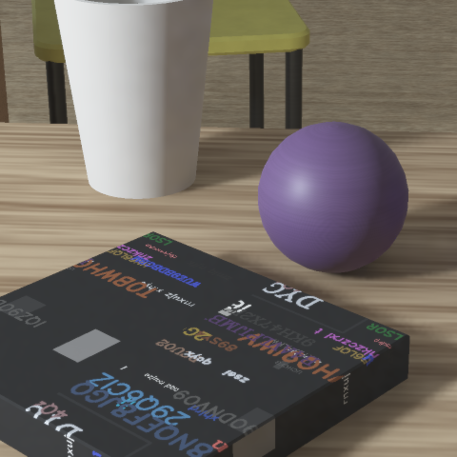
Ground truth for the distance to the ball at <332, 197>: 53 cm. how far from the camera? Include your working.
Depth ≈ 53.0 cm (given)
Answer: 53.0 cm
